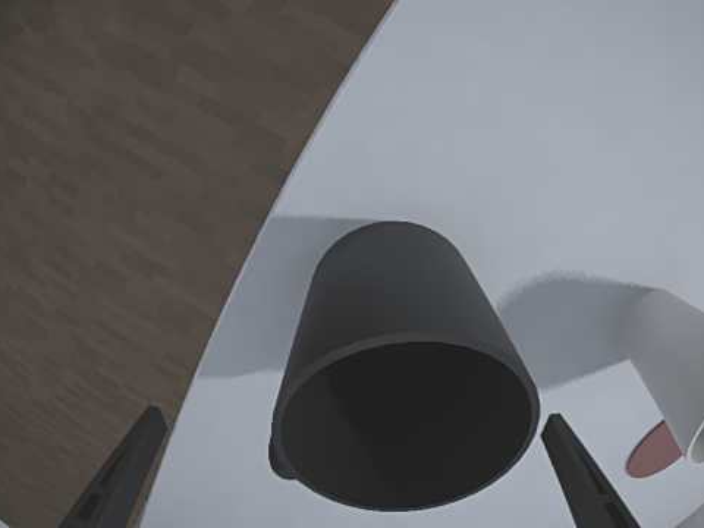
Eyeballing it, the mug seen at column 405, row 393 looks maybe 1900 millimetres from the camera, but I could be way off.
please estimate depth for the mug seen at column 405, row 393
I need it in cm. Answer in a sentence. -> The z-distance from the camera to the mug seen at column 405, row 393 is 19.9 centimetres.
